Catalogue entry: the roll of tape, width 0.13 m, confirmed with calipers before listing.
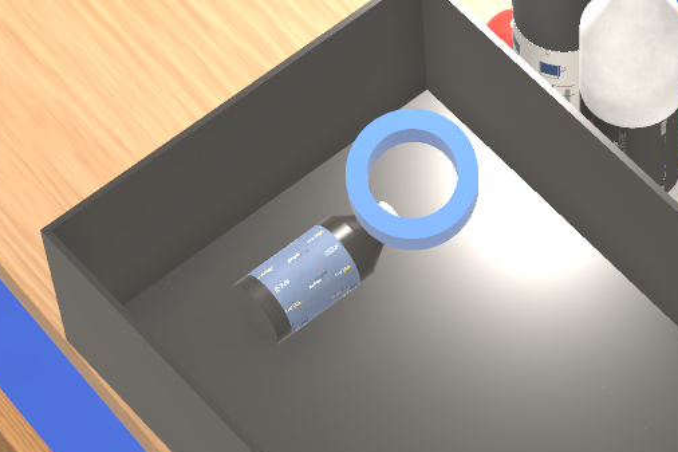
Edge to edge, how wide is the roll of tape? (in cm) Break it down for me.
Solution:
Real span: about 13.0 cm (given)
So the width is 13.0 cm.
